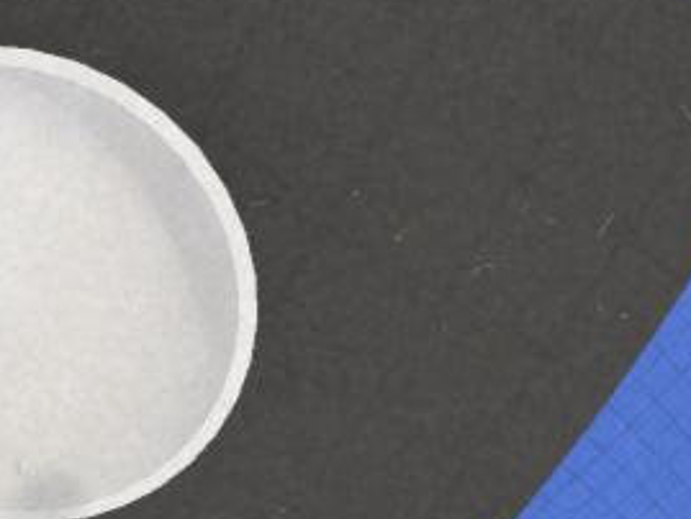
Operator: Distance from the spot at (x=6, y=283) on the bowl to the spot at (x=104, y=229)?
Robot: 0.023 m
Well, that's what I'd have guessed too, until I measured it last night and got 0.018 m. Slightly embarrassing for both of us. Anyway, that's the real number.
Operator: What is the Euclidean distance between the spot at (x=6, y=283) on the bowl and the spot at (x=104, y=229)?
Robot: 0.018 m
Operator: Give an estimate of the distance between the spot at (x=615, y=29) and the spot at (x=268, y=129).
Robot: 0.057 m
